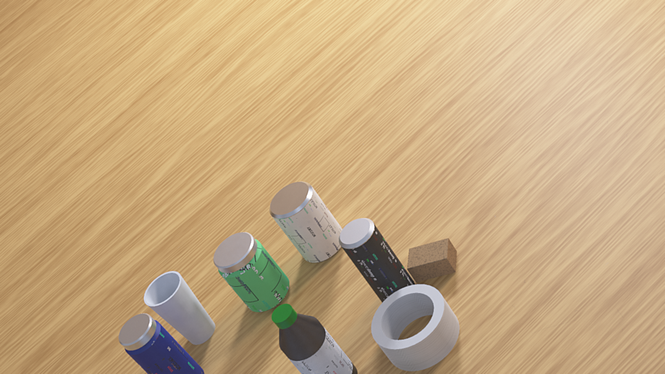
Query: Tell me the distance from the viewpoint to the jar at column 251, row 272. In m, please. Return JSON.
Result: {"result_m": 1.55}
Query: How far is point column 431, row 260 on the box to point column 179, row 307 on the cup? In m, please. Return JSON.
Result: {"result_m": 0.39}
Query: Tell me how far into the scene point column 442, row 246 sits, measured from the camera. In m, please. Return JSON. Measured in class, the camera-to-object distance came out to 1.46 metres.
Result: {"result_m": 1.46}
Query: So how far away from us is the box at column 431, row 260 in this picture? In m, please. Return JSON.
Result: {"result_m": 1.45}
